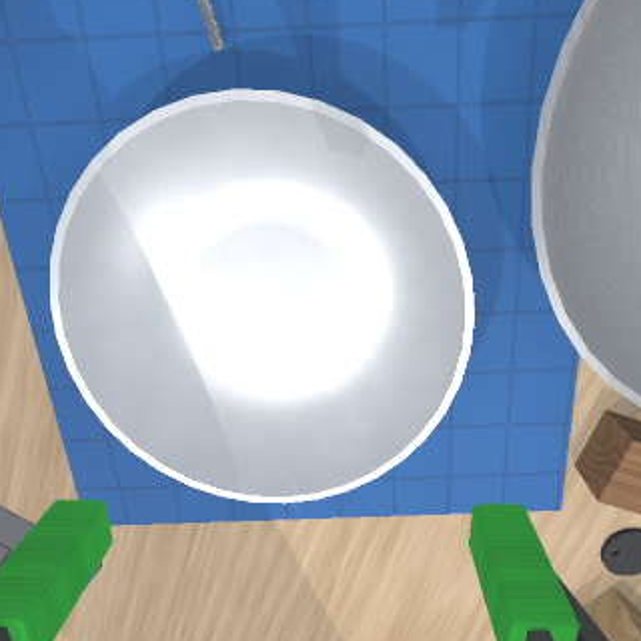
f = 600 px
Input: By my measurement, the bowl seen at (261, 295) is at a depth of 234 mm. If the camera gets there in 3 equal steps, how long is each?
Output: 78 mm
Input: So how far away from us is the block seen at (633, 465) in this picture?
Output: 220 mm
